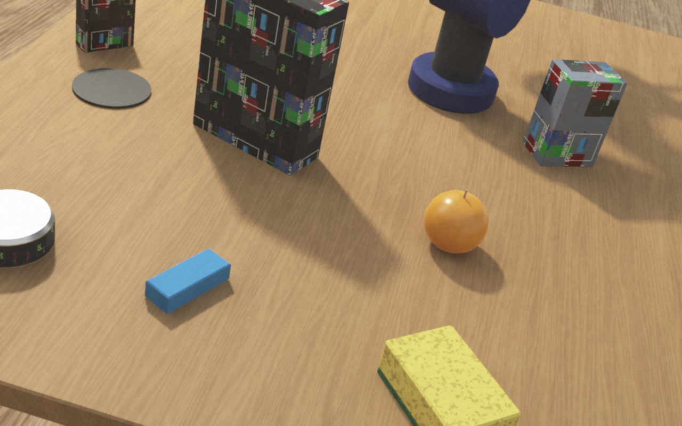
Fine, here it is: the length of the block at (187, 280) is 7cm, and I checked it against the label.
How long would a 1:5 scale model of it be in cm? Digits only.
1.4
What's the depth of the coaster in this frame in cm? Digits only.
95.5
